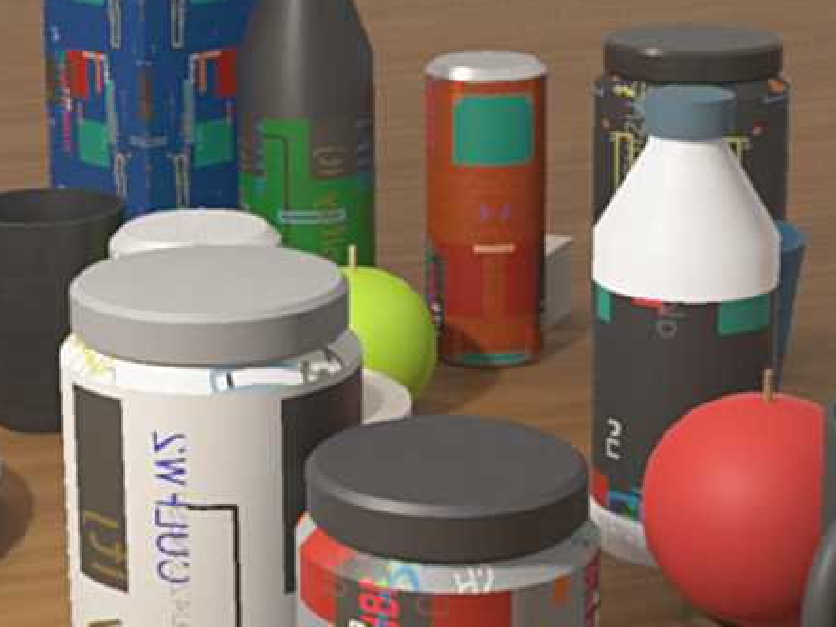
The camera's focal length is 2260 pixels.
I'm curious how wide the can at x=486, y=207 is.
Approximately 5.2cm

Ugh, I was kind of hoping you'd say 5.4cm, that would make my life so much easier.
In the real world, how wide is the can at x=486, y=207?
Approximately 5.2cm

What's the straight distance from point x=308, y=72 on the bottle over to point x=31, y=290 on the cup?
Approximately 15.3cm

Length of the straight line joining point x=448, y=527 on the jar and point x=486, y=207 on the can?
Approximately 44.2cm

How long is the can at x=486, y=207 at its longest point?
Approximately 13.9cm

